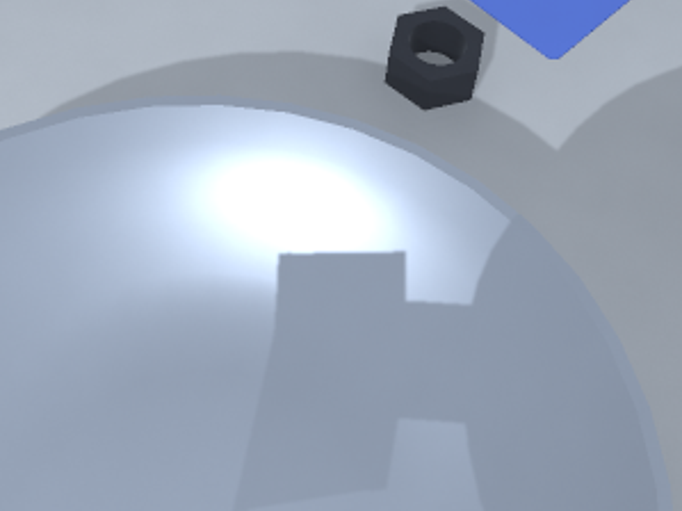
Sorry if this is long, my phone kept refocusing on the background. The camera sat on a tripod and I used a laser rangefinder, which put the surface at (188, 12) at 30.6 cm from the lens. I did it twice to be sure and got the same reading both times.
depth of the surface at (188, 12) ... 30.6 cm
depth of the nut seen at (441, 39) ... 29.9 cm
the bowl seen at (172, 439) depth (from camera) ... 24 cm
